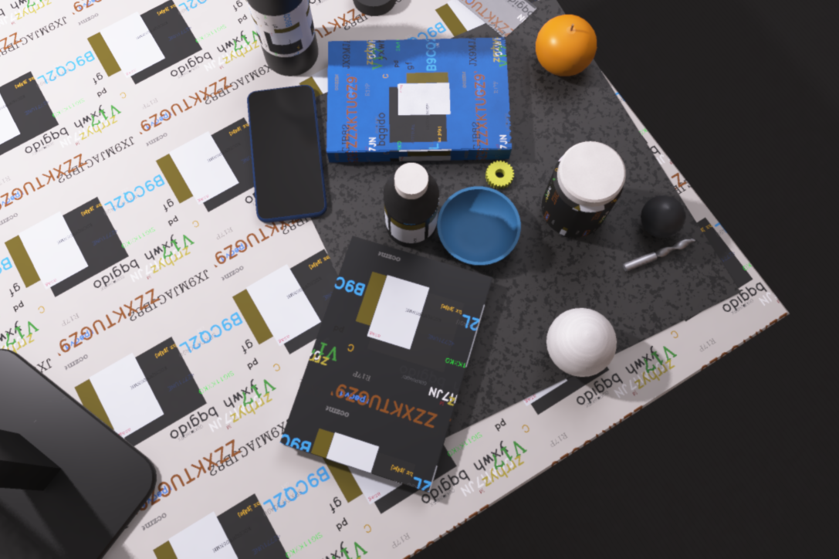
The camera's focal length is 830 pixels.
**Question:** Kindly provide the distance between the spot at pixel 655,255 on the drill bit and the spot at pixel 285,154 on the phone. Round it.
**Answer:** 39 centimeters

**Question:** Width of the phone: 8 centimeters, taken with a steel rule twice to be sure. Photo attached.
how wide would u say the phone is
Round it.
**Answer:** 8 centimeters

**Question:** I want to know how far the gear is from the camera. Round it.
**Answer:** 95 centimeters

